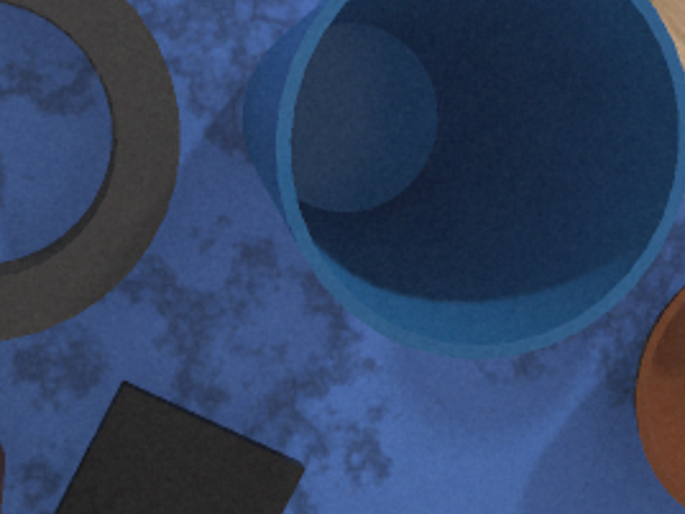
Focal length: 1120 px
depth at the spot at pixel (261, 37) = 33 cm
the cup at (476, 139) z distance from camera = 32.1 cm
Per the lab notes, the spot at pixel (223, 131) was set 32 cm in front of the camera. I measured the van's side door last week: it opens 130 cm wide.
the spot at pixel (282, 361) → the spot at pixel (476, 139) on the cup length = 8.7 cm
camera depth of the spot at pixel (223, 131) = 32 cm
